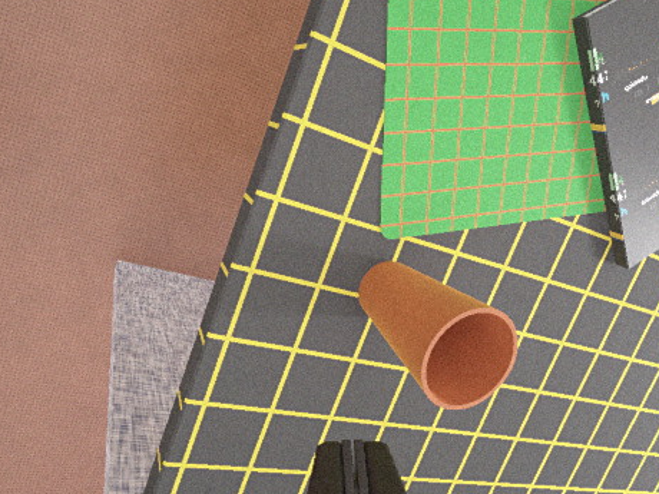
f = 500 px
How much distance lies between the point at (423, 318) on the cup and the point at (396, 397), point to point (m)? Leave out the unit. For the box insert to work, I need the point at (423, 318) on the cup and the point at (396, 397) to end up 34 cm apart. 0.159
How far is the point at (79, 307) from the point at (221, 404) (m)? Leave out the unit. 0.833
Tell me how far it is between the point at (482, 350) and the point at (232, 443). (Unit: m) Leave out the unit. 0.201
